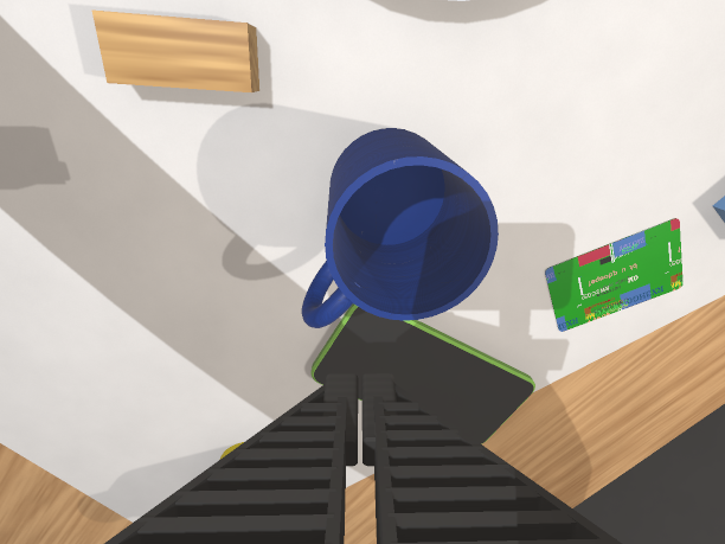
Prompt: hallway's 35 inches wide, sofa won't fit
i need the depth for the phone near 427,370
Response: Approximately 11.2 inches.

